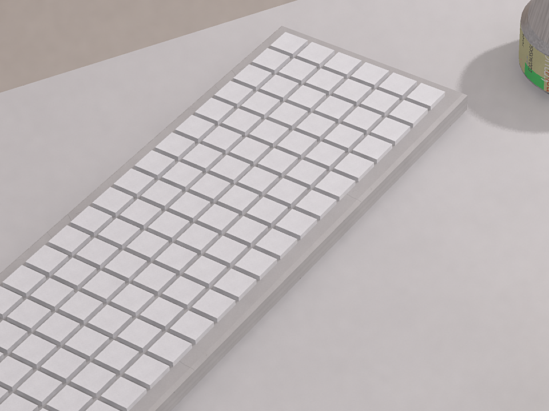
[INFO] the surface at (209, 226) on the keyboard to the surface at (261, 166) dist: 0.057 metres.
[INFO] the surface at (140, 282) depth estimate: 1.122 metres.
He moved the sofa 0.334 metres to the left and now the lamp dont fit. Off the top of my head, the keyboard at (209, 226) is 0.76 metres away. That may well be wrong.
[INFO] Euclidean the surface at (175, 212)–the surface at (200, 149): 0.053 metres.
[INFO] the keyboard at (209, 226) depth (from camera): 1.156 metres.
